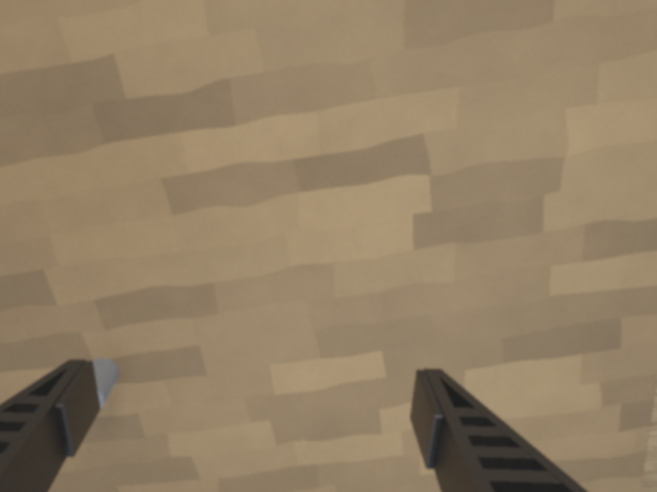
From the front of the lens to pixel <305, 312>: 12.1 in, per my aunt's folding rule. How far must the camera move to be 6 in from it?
That would be 6.1 in.
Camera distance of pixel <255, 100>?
Along the camera's viewing axis, pixel <255, 100> is 10.3 in out.
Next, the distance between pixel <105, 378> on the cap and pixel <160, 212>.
The segment joining pixel <105, 378> on the cap and pixel <160, 212> has a length of 4.5 in.
